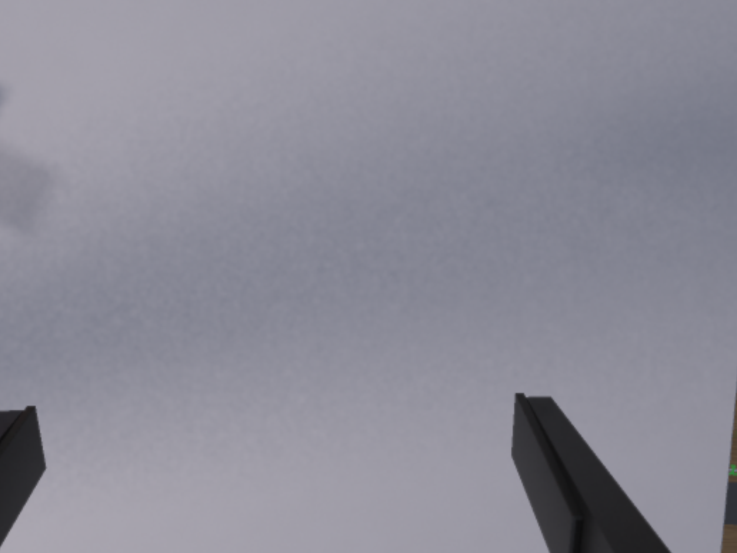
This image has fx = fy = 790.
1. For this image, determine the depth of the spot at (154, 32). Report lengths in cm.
44.6 cm
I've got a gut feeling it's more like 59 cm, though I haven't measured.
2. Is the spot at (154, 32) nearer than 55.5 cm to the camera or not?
yep
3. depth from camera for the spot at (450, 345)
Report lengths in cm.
47 cm
